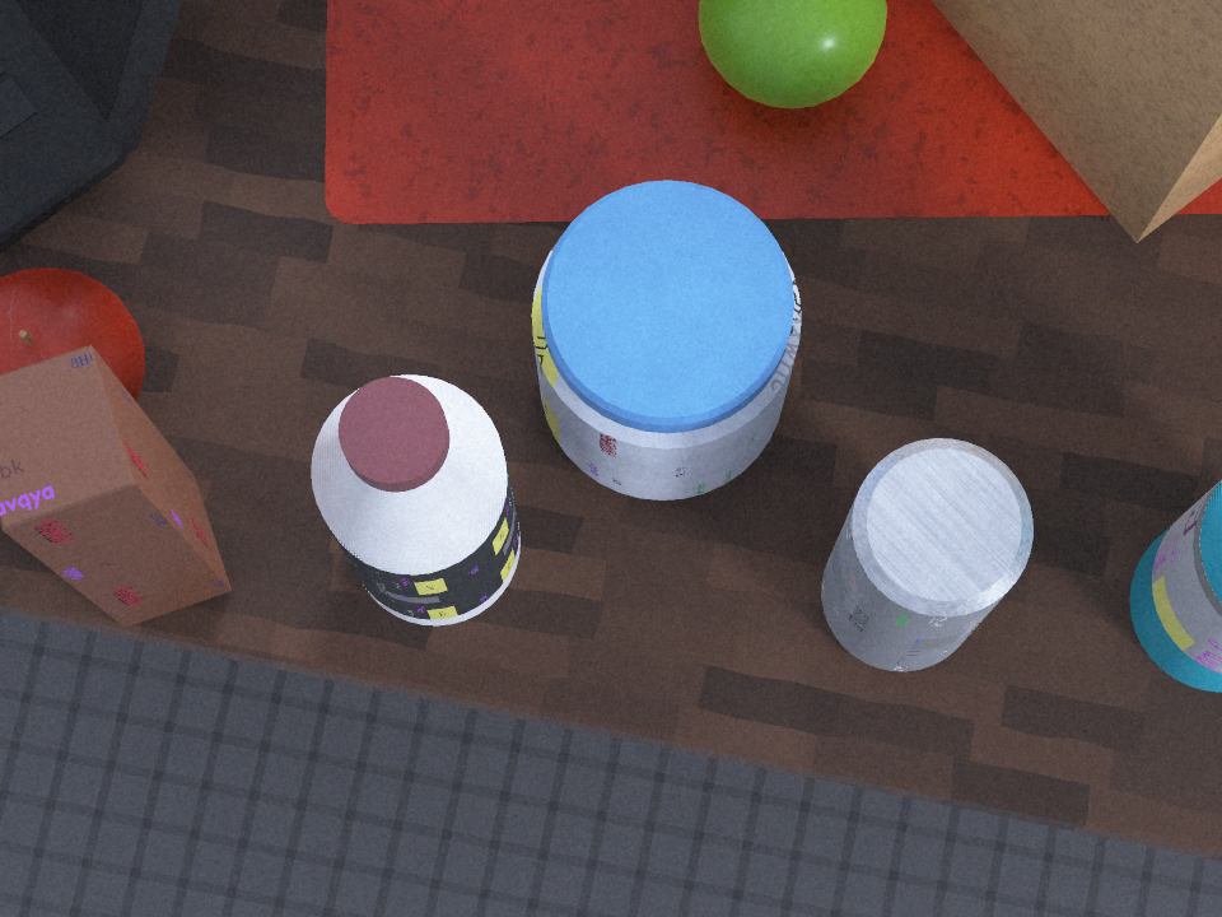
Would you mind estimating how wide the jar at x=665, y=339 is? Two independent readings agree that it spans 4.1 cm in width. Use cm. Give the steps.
Real span ≈ 4.1 cm, as given
No estimate is needed, so the answer is 4.1 cm.
